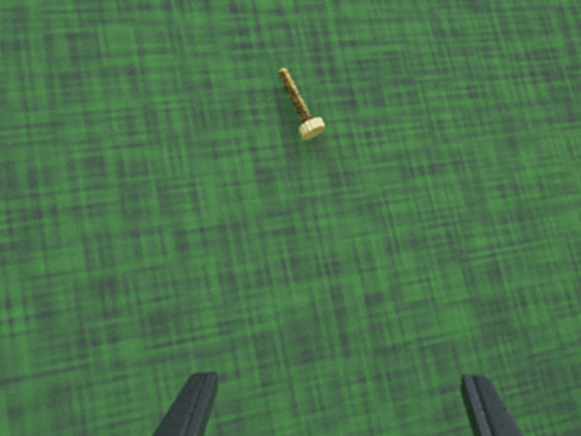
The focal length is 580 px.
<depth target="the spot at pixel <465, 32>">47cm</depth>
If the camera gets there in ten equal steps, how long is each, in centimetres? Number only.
4.7
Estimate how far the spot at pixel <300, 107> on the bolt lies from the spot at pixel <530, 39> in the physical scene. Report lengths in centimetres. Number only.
22
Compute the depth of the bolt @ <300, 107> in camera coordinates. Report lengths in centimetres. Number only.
40.9
